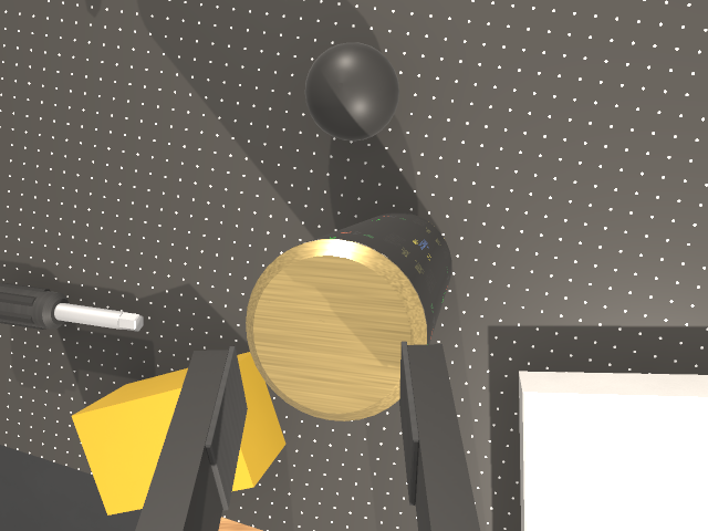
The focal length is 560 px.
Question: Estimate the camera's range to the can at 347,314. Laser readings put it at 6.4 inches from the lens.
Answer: 6.4 inches

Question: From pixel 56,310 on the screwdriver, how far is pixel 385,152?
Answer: 8.6 inches

